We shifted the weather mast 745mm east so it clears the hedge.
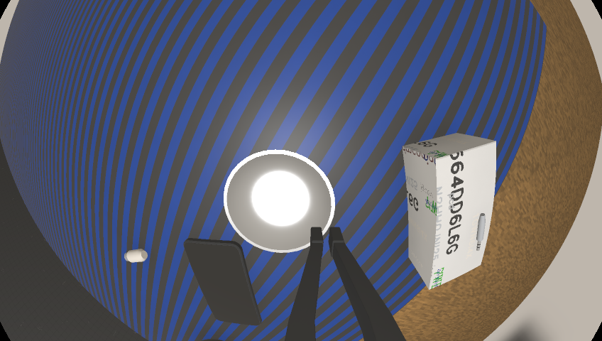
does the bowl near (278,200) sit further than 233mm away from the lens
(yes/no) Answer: No
